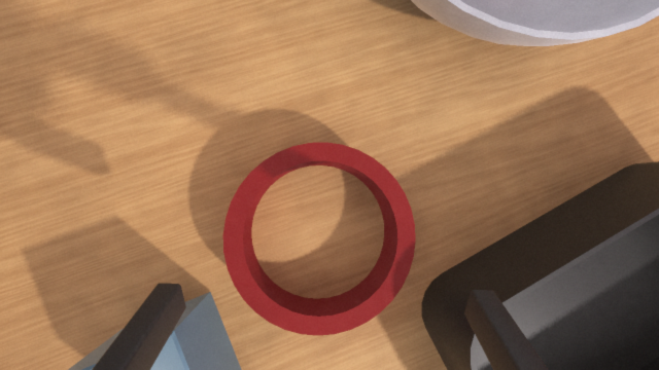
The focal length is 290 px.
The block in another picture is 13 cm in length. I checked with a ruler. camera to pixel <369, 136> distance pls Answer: 17 cm.
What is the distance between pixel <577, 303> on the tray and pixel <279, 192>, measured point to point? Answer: 19.2 cm.
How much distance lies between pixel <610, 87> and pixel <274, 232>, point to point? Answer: 23 cm.
